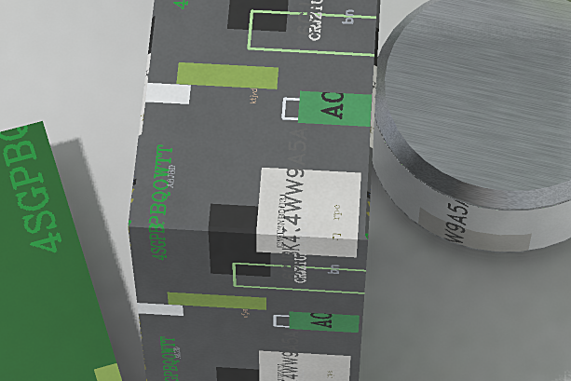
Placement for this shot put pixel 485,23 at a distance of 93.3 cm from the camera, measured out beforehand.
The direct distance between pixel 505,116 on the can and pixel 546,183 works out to 3.6 cm.
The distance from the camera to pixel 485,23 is 93.3 cm.
